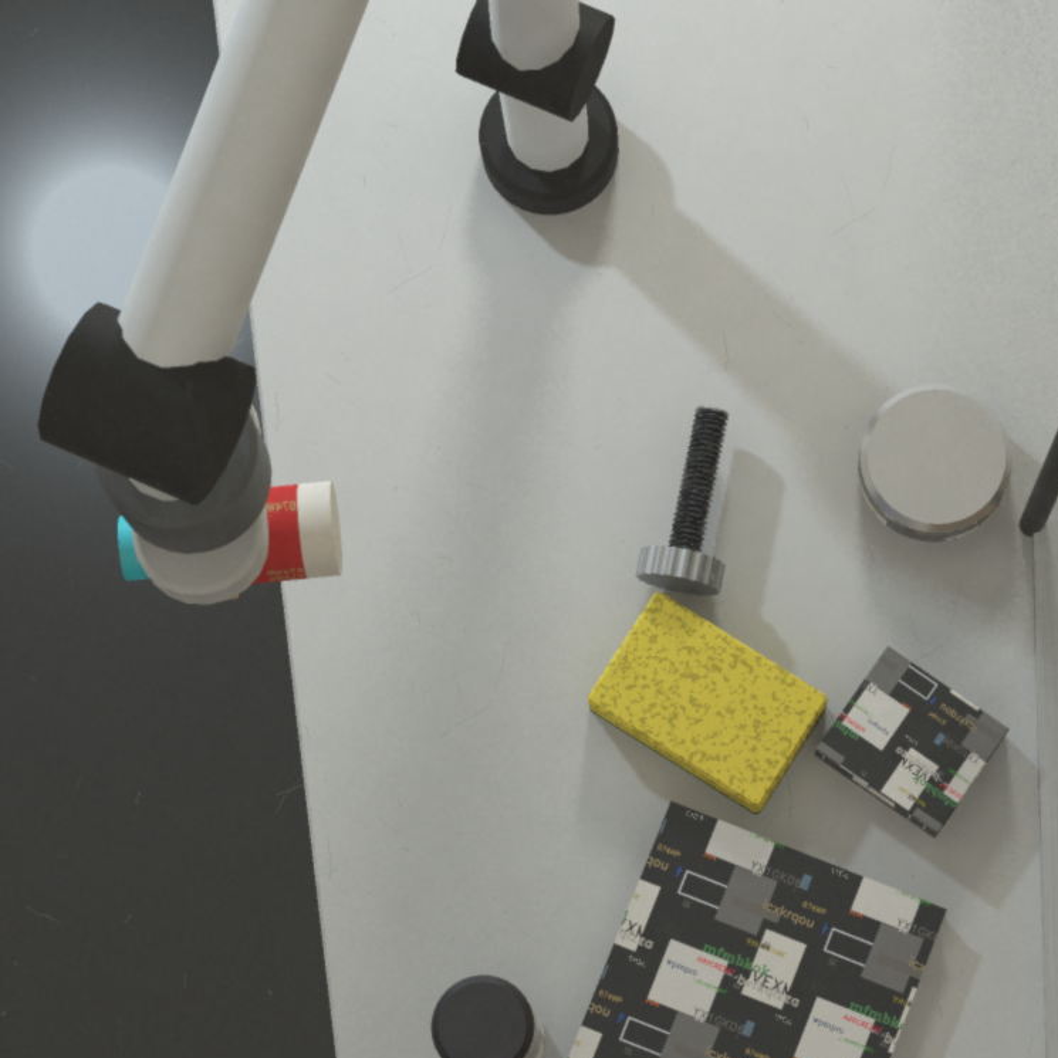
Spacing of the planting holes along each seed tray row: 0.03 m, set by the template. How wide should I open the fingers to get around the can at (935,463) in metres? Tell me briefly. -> Somewhere near 0.08 m.
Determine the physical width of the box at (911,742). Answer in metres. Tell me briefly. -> The box at (911,742): about 0.08 m.
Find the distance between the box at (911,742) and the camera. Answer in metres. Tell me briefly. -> Looks like 1.95 m.
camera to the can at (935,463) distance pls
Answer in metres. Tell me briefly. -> 1.97 m, roughly.
